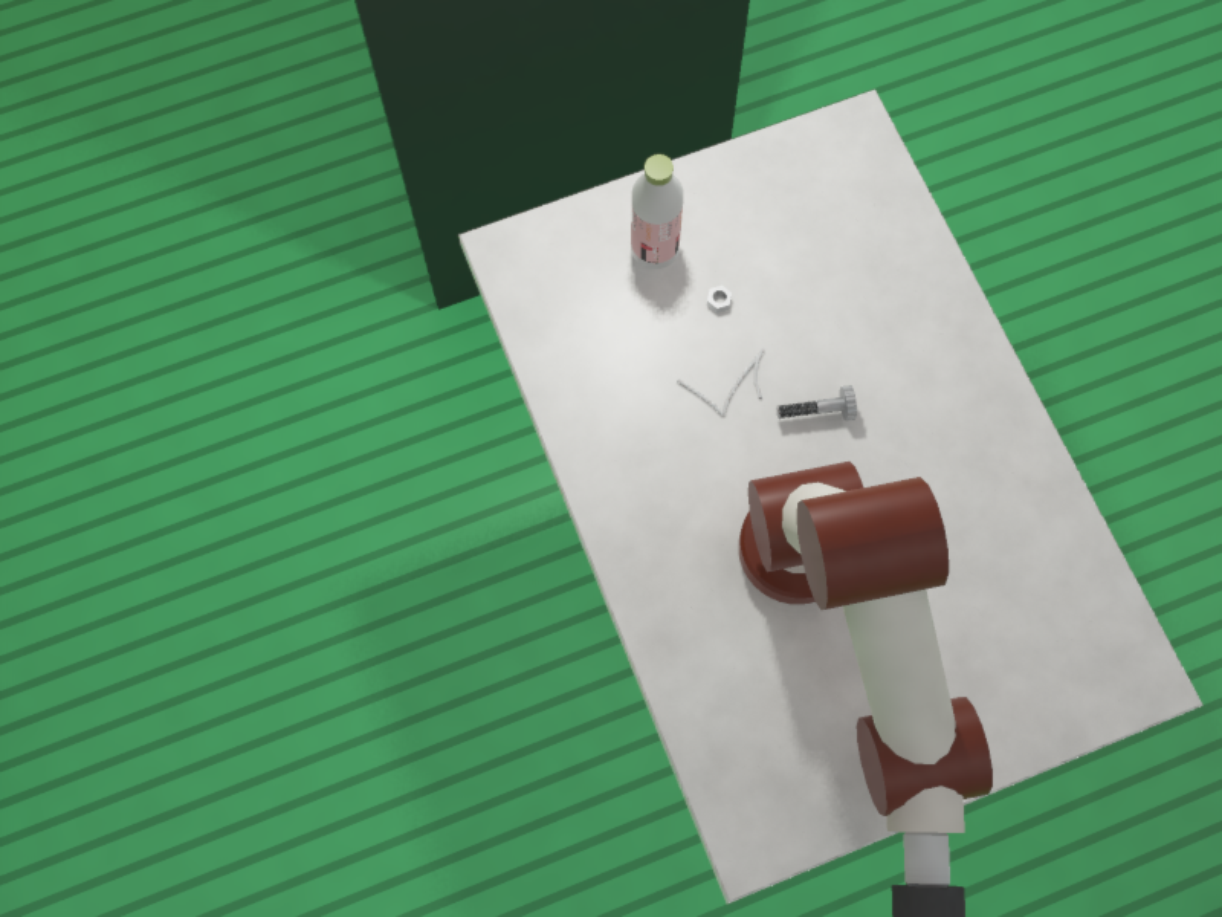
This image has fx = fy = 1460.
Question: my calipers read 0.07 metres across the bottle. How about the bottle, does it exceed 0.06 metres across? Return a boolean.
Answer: true

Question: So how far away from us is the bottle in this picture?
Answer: 1.95 metres

